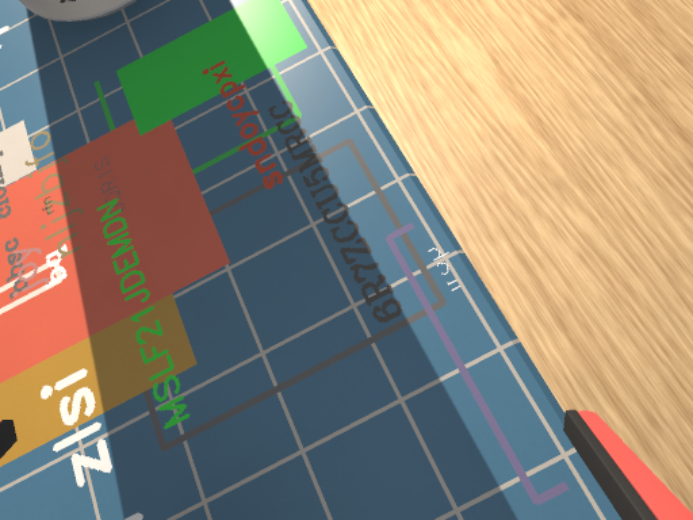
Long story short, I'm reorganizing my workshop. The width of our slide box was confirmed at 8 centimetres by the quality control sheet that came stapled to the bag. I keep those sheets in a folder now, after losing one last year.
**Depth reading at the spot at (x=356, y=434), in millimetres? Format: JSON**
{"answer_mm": 128}

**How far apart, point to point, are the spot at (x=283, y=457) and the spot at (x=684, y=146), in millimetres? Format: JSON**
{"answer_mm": 851}

